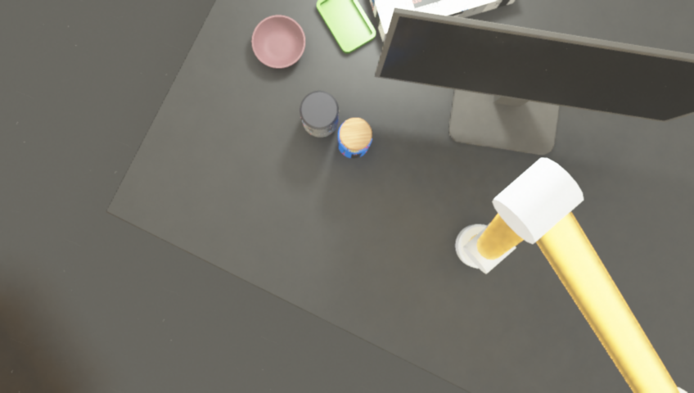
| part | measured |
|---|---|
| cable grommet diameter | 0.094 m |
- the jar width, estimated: 0.062 m
